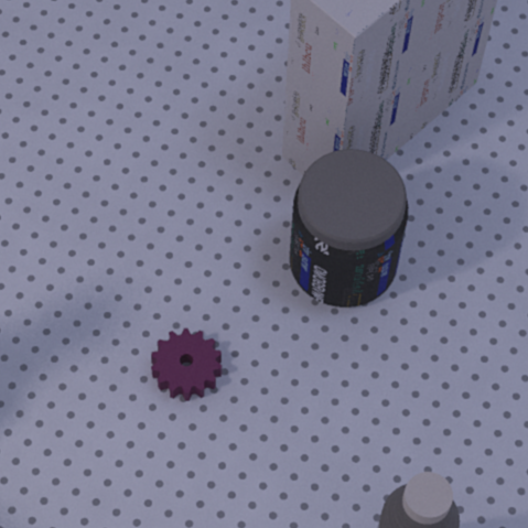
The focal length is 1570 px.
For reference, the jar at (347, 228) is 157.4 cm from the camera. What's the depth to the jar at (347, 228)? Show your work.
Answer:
Distance from the camera ≈ 157.4 cm (given)
There's nothing to calculate: the depth is 157.4 cm.
